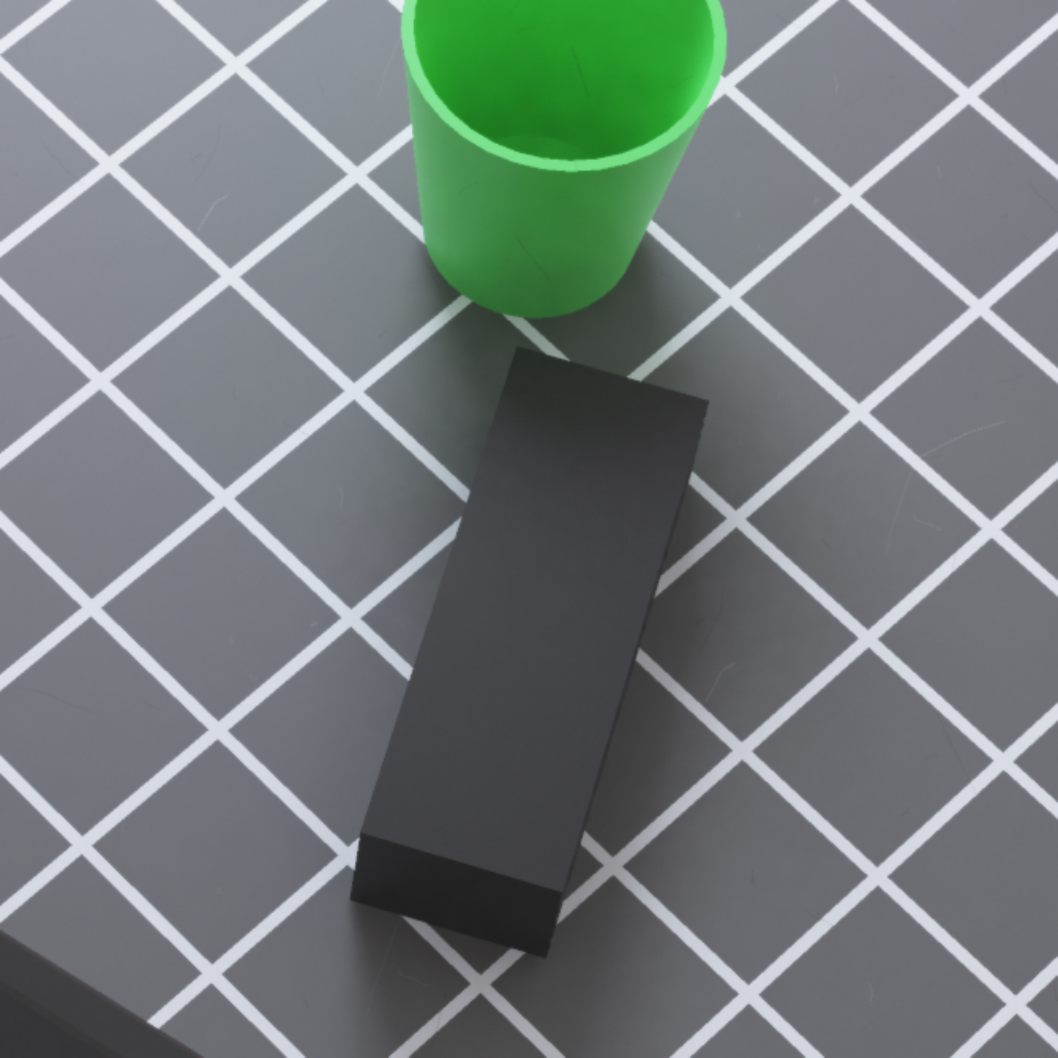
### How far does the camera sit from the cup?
1.4 meters

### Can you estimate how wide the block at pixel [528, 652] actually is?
0.05 meters

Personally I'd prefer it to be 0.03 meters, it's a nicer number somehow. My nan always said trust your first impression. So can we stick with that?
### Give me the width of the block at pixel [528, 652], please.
0.05 meters

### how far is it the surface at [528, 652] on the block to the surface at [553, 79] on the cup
0.17 meters

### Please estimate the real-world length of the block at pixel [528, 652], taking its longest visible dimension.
0.15 meters

